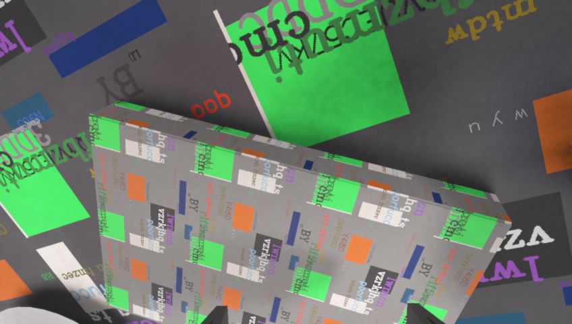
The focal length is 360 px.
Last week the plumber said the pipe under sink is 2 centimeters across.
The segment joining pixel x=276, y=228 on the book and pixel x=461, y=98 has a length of 11 centimeters.
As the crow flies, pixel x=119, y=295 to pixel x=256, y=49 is 20 centimeters.
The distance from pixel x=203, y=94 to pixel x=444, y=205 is 14 centimeters.
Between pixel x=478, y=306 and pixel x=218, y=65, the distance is 21 centimeters.
